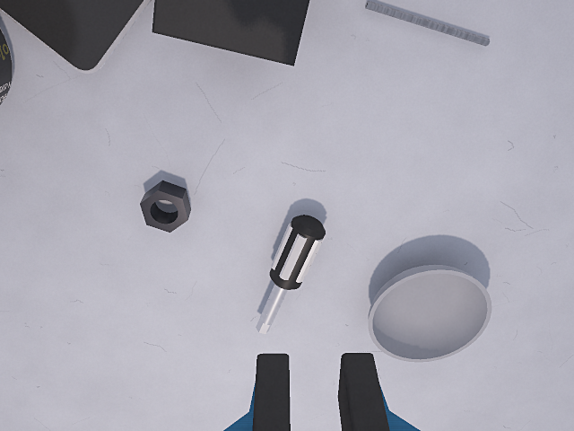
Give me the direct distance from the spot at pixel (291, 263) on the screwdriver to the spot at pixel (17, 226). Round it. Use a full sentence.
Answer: The Euclidean distance from the spot at pixel (291, 263) on the screwdriver to the spot at pixel (17, 226) measures 18 centimetres.
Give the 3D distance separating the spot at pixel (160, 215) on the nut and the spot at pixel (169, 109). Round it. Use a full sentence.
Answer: Taking depth into account, the spot at pixel (160, 215) on the nut and the spot at pixel (169, 109) are 7 centimetres apart.
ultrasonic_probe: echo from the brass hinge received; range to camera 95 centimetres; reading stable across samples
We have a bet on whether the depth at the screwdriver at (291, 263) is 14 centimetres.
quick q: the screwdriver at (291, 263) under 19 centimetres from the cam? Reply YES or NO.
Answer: NO
